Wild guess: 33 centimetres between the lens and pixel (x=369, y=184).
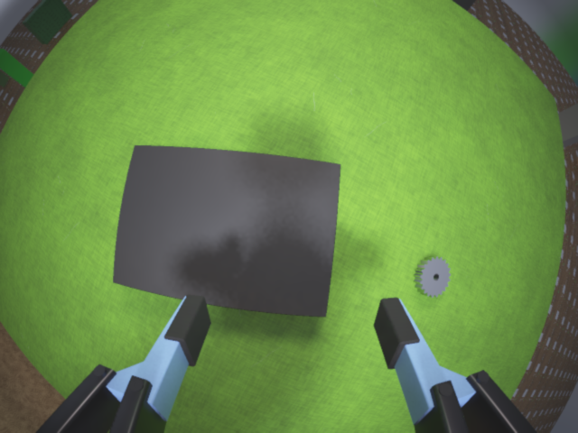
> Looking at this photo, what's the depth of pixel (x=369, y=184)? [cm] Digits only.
23.7
